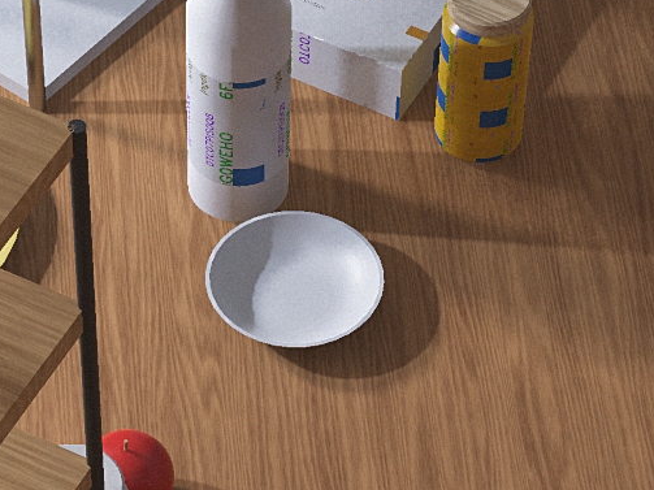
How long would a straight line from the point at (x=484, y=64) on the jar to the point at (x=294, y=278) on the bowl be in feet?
0.7 feet
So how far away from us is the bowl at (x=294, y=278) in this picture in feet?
7.6 feet
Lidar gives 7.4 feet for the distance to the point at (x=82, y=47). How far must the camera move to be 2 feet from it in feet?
5.4 feet
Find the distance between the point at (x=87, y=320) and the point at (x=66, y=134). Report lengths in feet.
0.4 feet
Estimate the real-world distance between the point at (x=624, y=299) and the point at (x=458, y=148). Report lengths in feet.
0.5 feet
